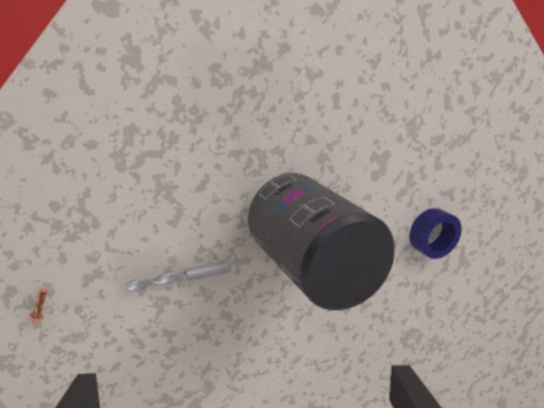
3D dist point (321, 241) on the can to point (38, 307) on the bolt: 223 millimeters.
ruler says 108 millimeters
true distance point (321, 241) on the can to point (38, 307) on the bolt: 108 millimeters.
